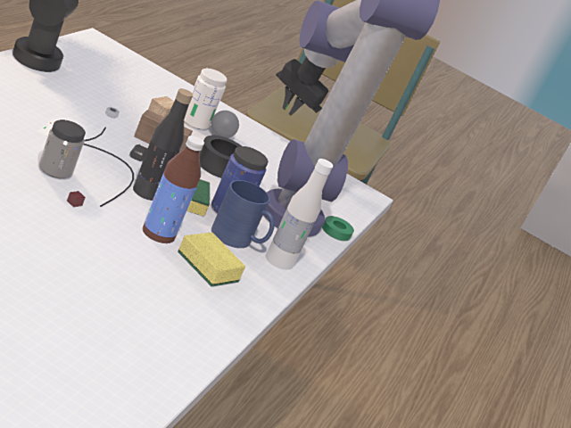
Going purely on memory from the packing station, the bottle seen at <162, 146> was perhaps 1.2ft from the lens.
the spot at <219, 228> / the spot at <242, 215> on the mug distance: 0.2ft
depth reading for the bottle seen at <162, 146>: 6.6ft
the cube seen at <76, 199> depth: 6.3ft
